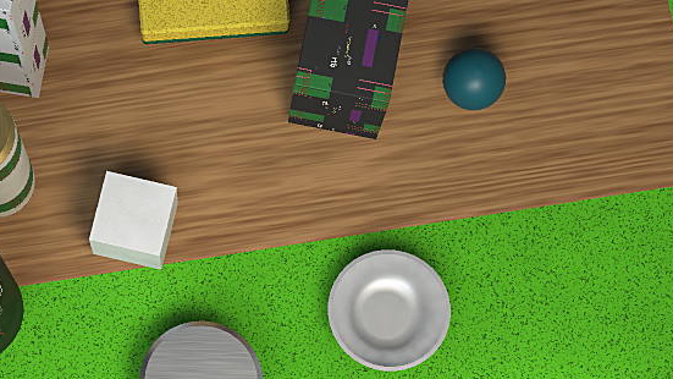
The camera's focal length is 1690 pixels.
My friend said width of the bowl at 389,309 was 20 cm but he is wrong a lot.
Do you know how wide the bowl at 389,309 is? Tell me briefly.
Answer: Just about 8.4 cm.
